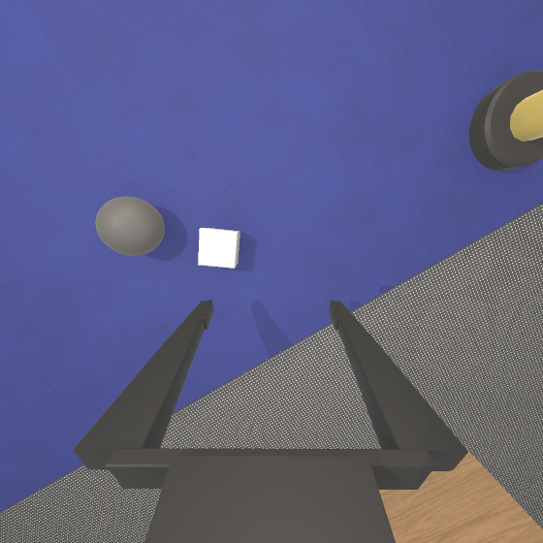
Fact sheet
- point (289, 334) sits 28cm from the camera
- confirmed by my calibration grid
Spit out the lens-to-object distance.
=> It's 28cm away.
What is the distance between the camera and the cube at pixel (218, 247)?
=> The camera is 21.7cm from the cube at pixel (218, 247).
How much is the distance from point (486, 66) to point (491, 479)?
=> Straight line: 152.5cm.
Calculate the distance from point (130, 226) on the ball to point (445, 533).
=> I get 155.9cm.
